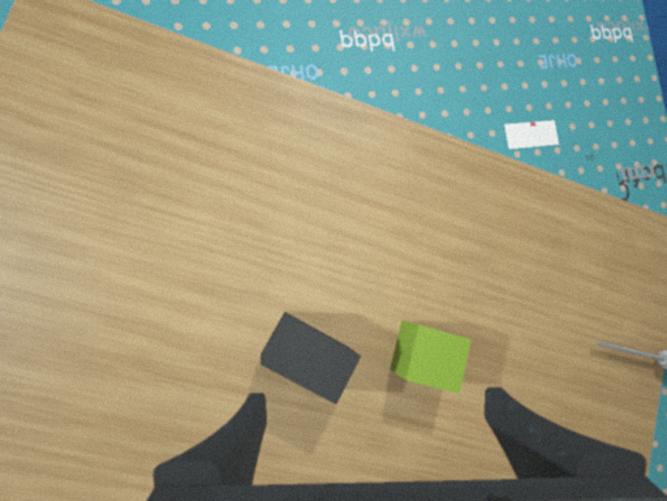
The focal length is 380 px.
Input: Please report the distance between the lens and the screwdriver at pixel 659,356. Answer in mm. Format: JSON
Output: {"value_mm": 337}
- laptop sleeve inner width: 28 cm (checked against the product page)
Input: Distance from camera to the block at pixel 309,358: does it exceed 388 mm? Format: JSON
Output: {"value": false}
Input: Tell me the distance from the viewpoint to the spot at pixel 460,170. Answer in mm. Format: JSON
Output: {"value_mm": 329}
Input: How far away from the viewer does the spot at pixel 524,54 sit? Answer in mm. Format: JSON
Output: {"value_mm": 352}
